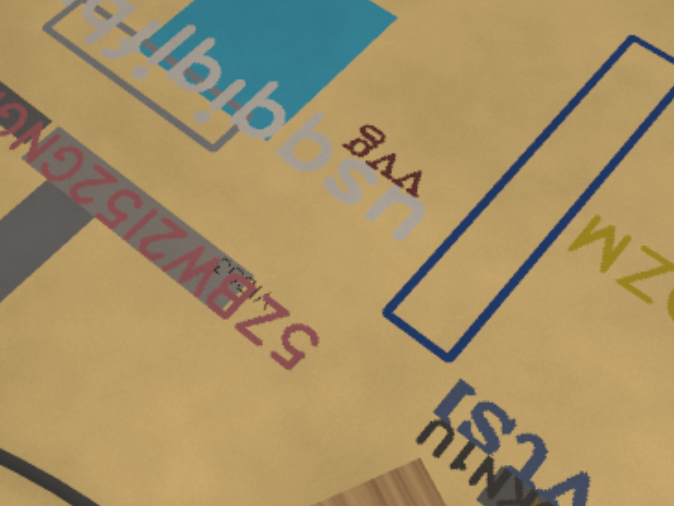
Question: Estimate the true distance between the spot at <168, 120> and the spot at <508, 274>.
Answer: Around 11.9 cm.

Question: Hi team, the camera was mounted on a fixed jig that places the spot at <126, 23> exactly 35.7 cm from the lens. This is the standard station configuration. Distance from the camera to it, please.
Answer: The camera is 35.7 cm from the spot at <126, 23>.

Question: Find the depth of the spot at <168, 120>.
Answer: The depth is 33.8 cm.

